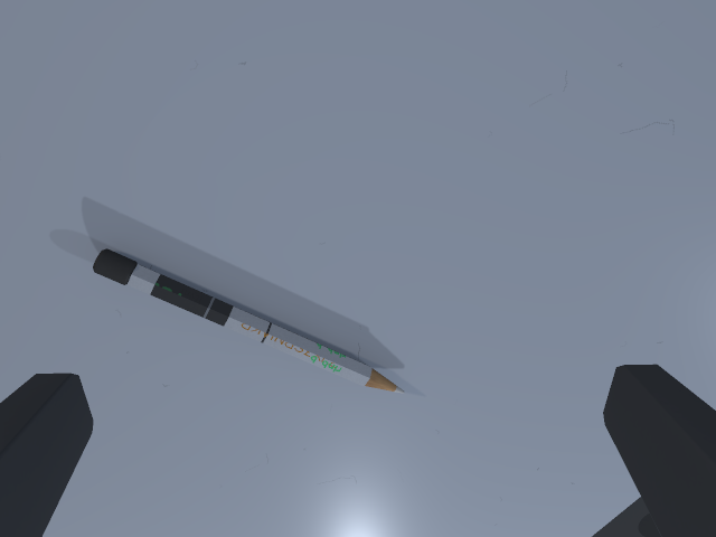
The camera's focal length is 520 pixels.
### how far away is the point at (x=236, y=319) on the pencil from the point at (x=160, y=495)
4.2 inches

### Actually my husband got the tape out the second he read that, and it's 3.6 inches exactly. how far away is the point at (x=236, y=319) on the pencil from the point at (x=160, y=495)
3.6 inches

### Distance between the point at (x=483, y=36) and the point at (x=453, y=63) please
0.4 inches

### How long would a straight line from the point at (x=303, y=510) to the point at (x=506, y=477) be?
3.2 inches

